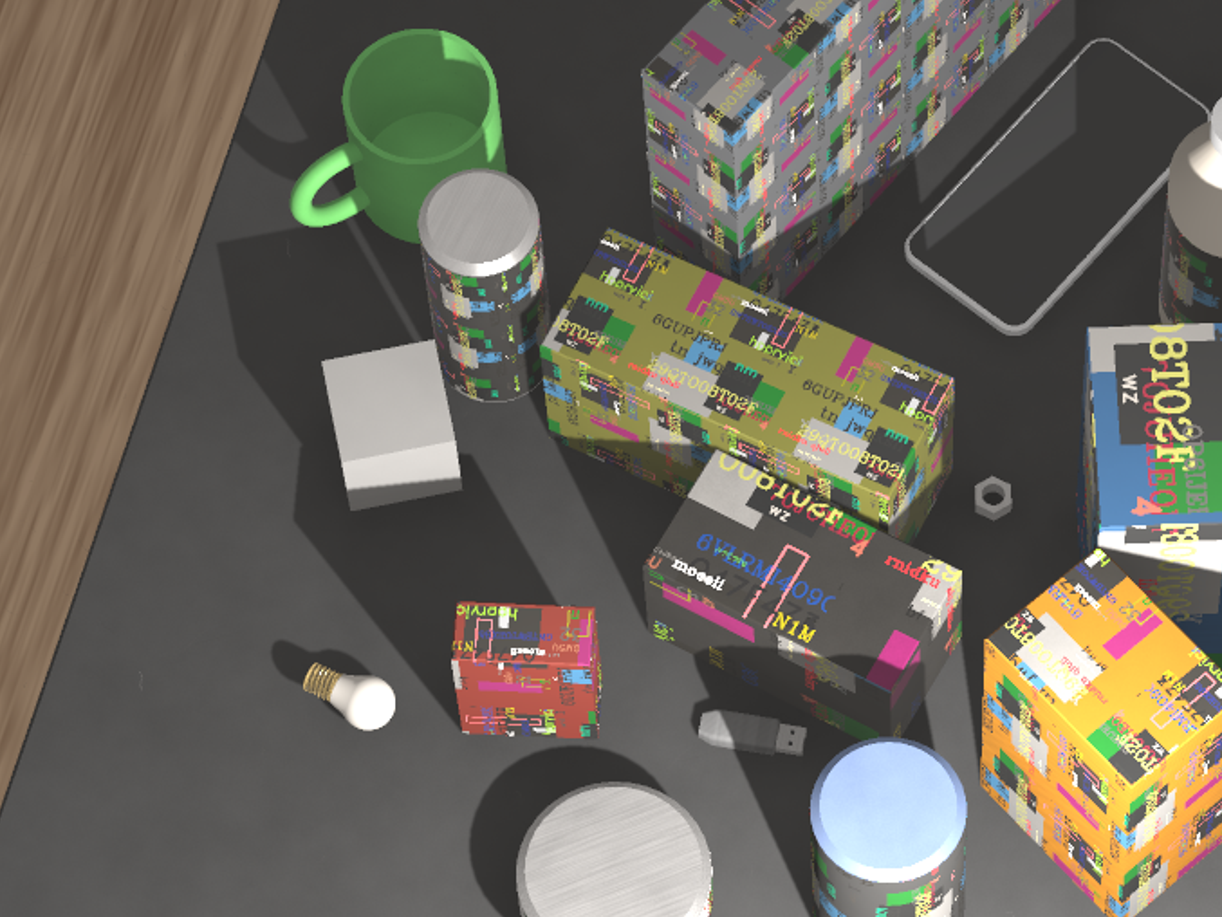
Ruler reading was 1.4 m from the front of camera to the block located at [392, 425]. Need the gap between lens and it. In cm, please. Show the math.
Depth = 140.0 cm (as stated)
There's nothing to calculate: the depth is 140.0 cm.
